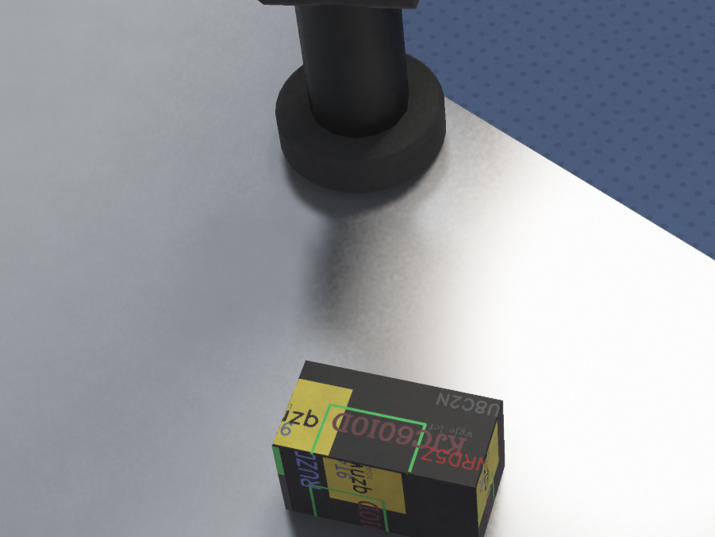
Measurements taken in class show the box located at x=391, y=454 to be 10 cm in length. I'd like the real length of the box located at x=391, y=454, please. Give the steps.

Real size: about 10.0 cm (from the question)
Answer: 10.0 cm
